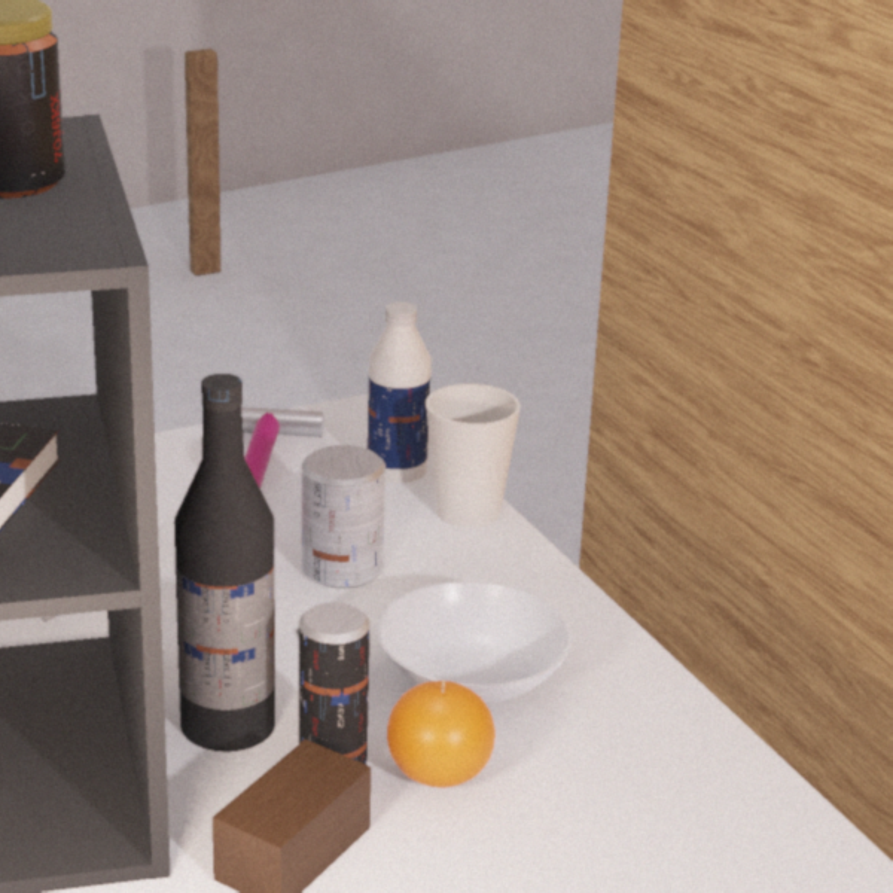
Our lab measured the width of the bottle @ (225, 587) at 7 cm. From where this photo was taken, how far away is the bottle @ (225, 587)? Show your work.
Physical size = 7.0 cm (your figure)
Opposite edges: (176, 562), (274, 562)
Size in the image = 274 - 176 = 98 px
Focal length ≈ 1960 px
Distance = focal length × physical size / size in the image = 1960 × 7.0 / 98 = 140.0 cm
